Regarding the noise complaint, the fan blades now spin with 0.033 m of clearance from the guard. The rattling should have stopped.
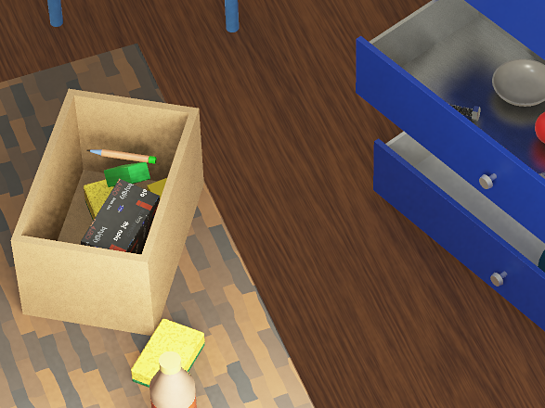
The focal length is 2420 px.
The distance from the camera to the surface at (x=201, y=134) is 4.98 m.
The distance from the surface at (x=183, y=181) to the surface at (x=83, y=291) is 0.22 m.
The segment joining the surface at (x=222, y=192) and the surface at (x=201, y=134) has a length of 0.16 m.
